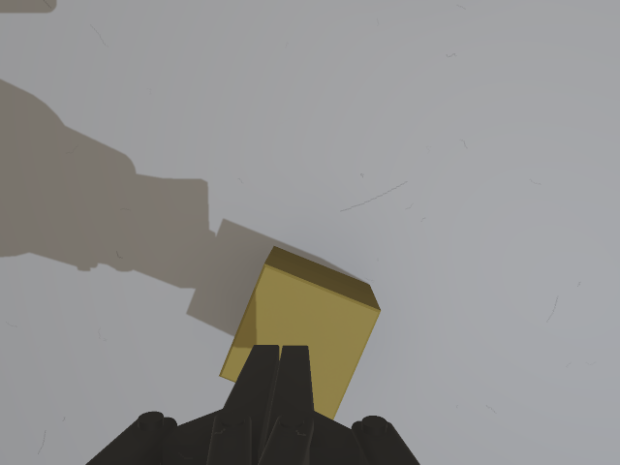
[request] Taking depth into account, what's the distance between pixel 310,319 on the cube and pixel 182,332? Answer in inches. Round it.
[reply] 3 inches.
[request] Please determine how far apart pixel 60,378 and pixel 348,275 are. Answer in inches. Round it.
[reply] 5 inches.
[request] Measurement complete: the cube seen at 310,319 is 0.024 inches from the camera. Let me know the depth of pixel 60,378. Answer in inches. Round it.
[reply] 9 inches.
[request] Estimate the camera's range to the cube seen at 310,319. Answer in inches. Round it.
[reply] About 7 inches, going by the photo. Is 0.024 inches a typo?
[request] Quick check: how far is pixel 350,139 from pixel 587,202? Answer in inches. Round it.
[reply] 4 inches.
